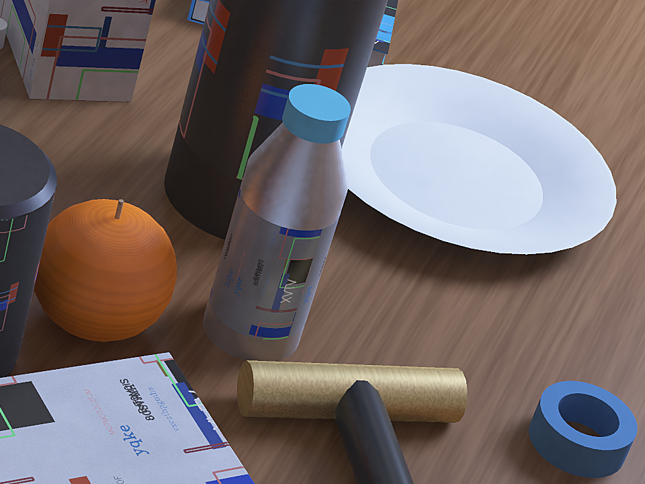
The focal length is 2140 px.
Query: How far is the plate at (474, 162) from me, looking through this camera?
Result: 1257mm
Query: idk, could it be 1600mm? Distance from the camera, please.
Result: 1257mm
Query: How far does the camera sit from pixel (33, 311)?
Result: 1053mm
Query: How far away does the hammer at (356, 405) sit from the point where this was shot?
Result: 1020mm
